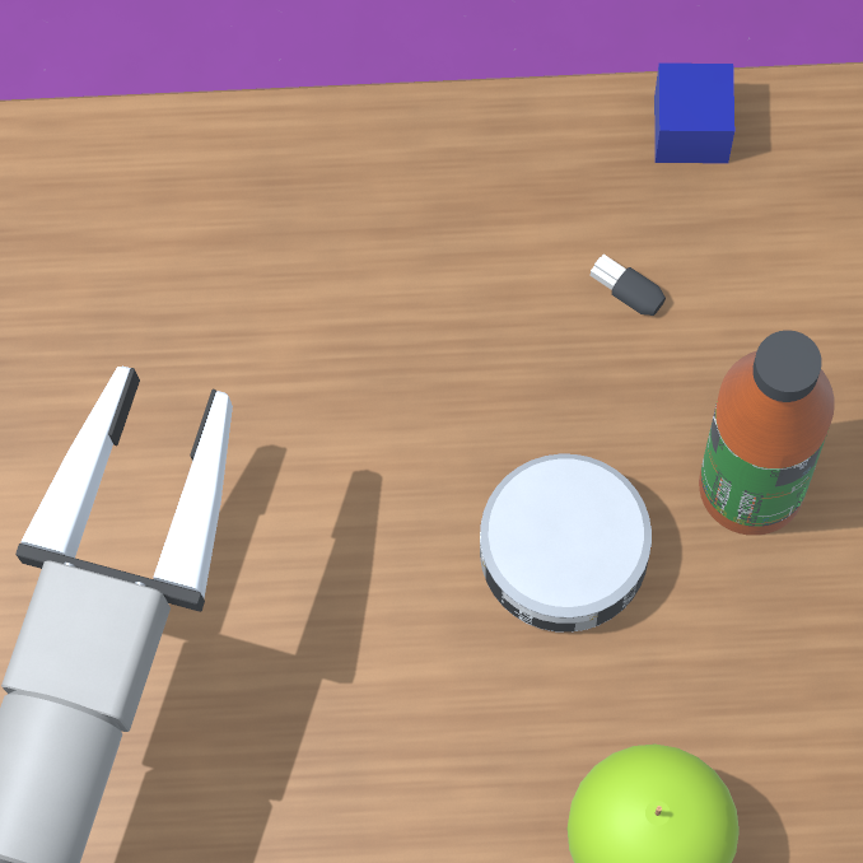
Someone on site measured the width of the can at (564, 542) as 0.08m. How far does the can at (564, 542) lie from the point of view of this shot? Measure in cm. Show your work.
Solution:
True span: about 8.0 cm (as stated)
Edges: (480, 543), (651, 543)
Span in the image = 651 - 480 = 171 px
Focal length: about 2860 px
Depth = focal length * true span / span in the image = 2860 * 8.0 / 171 = 133.8 cm
